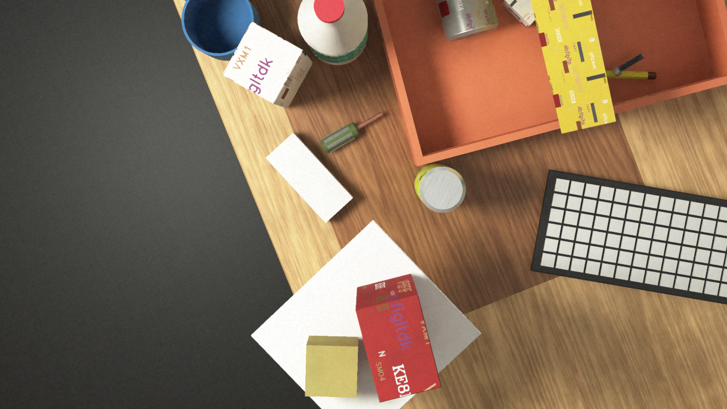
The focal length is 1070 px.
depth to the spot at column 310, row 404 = 233.3 centimetres
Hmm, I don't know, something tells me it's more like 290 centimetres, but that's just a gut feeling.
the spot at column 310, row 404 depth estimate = 233.3 centimetres
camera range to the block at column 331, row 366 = 113.3 centimetres
